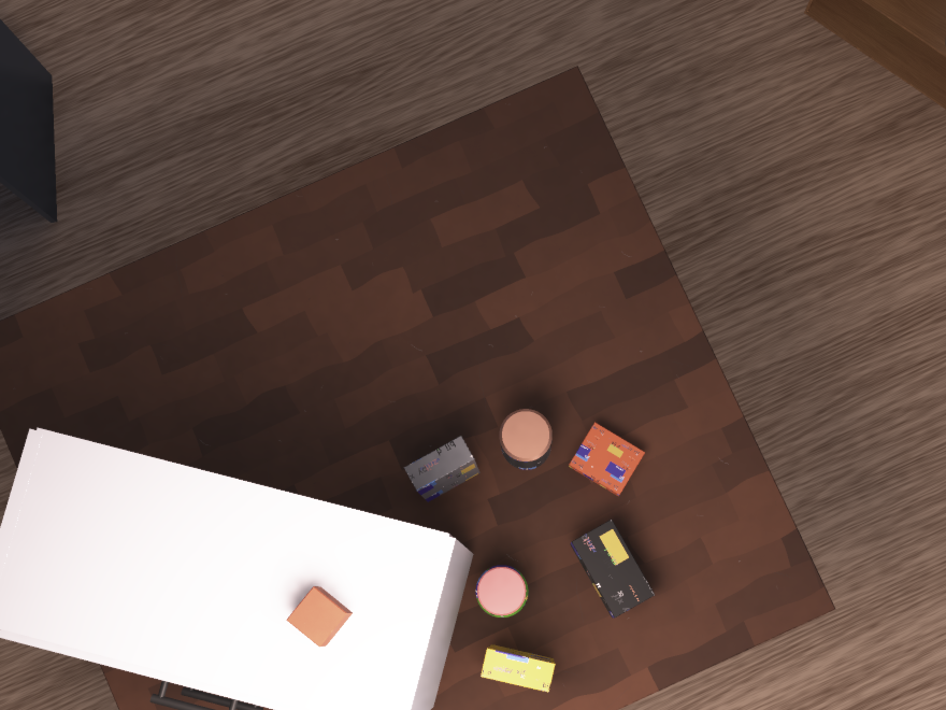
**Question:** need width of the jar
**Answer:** 7 cm wide.

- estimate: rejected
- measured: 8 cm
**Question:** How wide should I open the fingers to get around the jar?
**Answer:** 8 cm wide.

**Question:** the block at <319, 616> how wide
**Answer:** 6 cm

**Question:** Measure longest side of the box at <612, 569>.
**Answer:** 14 cm.

